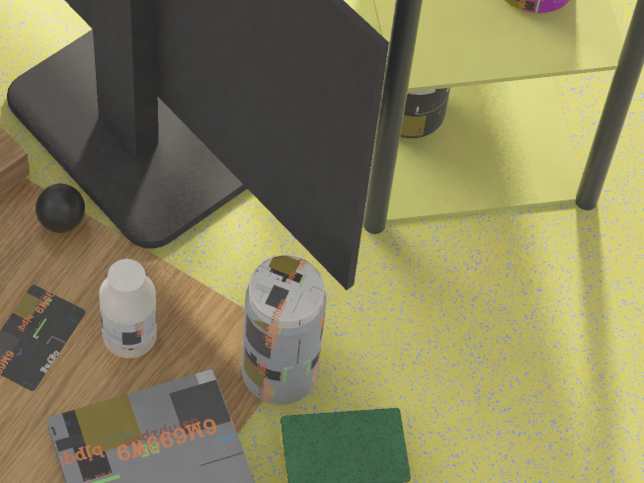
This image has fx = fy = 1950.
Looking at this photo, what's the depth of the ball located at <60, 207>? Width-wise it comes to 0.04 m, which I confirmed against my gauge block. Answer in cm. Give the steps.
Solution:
True span ≈ 4.0 cm (from the question)
Edges: (36, 208), (84, 208)
Apparent span = 84 − 36 = 48 px
Depth = focal length × true span / apparent span = 1950 × 4.0 / 48 = 162.5 cm
